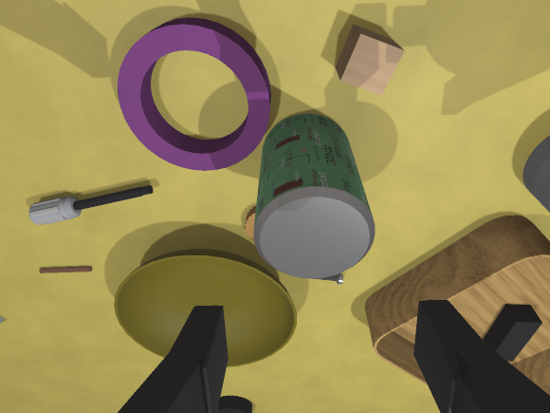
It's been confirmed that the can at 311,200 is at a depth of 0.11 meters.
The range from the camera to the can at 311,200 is 0.11 meters.
